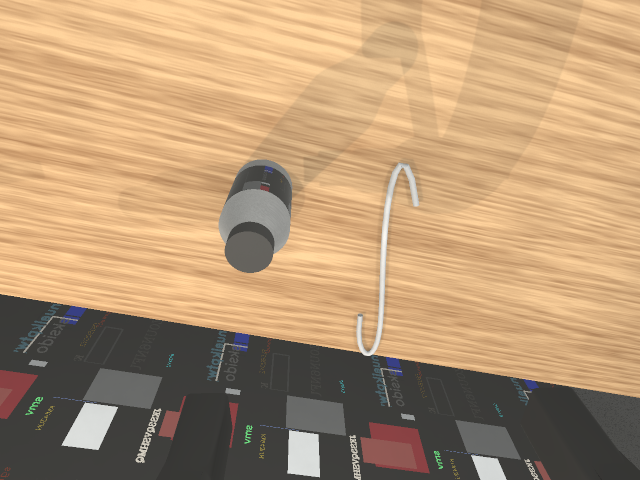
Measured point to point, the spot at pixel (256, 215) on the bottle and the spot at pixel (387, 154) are 13.3 cm apart.
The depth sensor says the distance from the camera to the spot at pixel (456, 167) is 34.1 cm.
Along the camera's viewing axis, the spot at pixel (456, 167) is 34.1 cm out.
